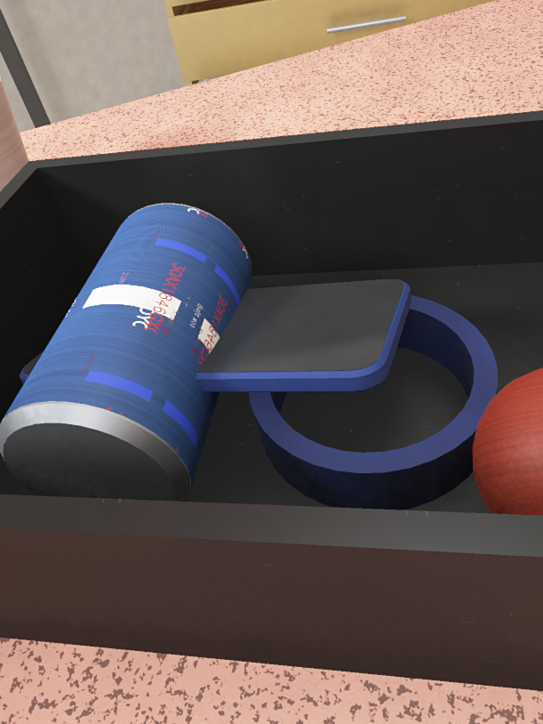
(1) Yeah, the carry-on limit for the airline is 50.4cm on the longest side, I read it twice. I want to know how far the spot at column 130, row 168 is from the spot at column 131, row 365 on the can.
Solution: Roughly 13.4cm
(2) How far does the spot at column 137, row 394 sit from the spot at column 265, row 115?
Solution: Roughly 36.4cm
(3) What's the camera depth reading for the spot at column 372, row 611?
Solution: Roughly 14.6cm
